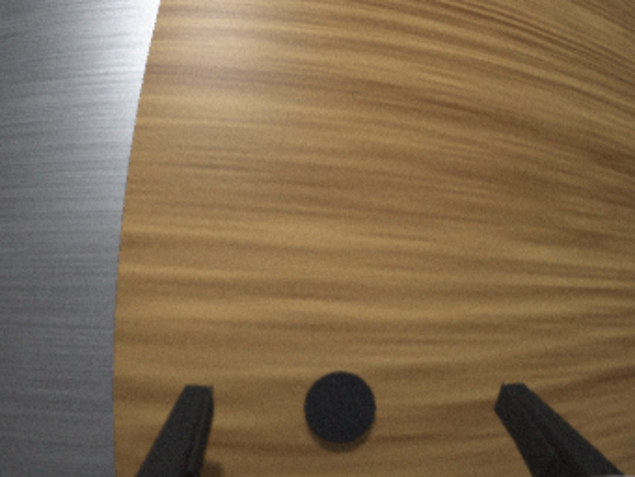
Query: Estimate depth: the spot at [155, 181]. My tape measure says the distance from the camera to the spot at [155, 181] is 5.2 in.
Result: 5.2 in.
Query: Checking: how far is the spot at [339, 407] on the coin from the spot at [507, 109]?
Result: 5.9 in.
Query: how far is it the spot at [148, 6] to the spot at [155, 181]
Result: 3.7 in.
